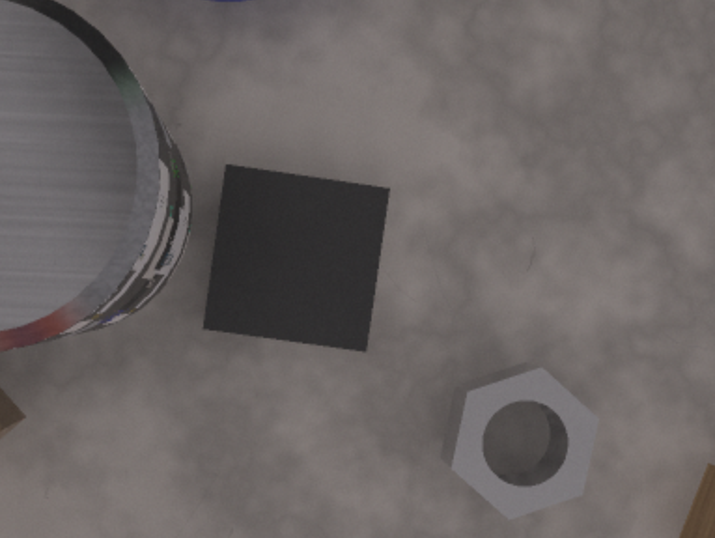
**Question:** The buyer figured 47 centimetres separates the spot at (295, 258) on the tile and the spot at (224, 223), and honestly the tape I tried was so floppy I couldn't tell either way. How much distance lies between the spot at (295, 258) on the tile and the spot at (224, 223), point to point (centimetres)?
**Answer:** 2.3cm

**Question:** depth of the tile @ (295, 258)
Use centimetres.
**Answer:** 32.5cm

